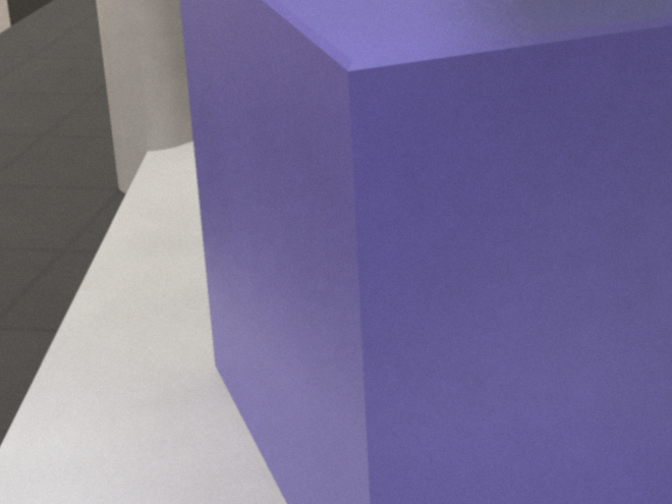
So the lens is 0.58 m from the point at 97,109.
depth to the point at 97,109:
0.58 m
